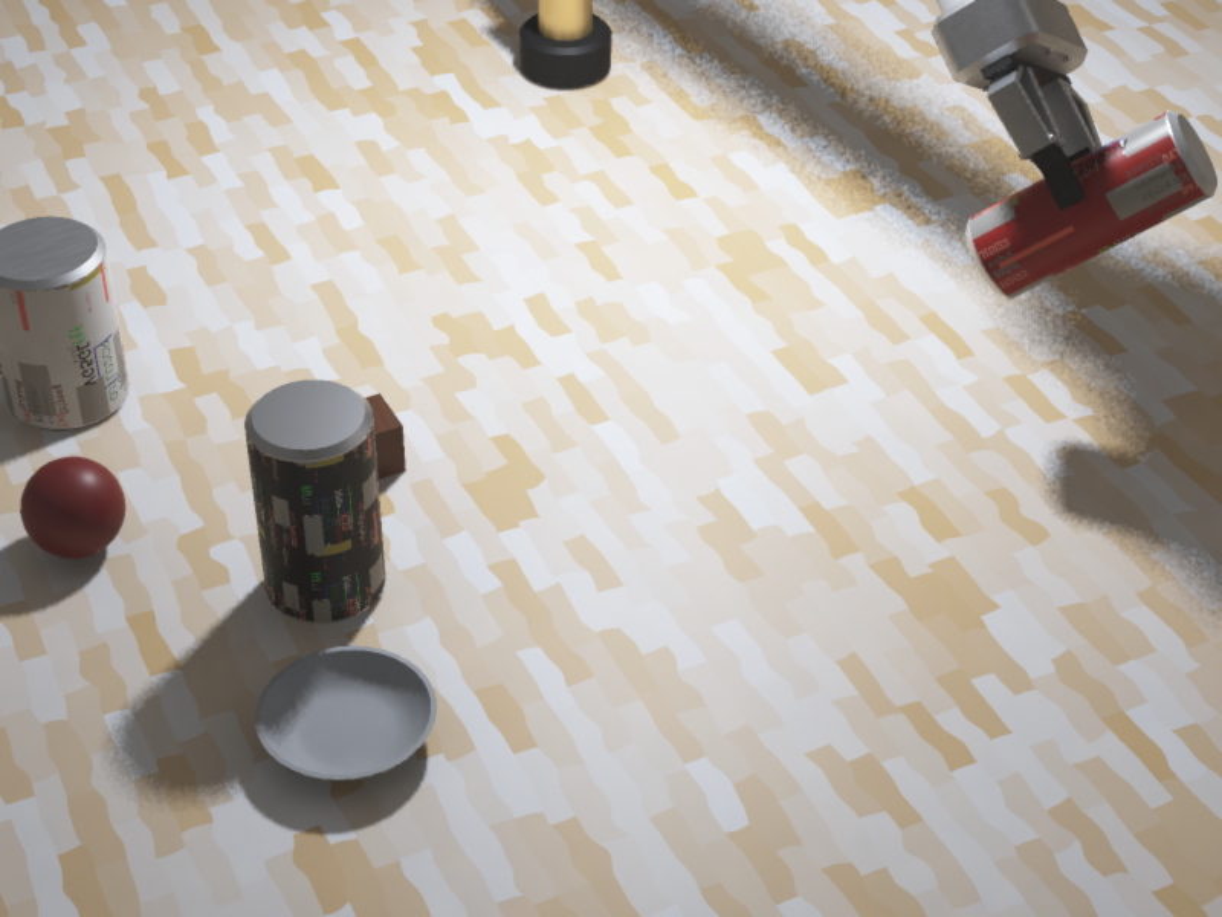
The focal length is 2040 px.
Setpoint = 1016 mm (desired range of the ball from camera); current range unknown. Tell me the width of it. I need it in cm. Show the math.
Depth ≈ 111.6 cm
Opposite edges: (36, 544), (109, 471)
Span in pixels = √((109 − 36)² + (544 − 471)²) = 103 px
Real span = depth × span in pixels ÷ focal length = 111.6 × 103 ÷ 2040 = 5.6 cm
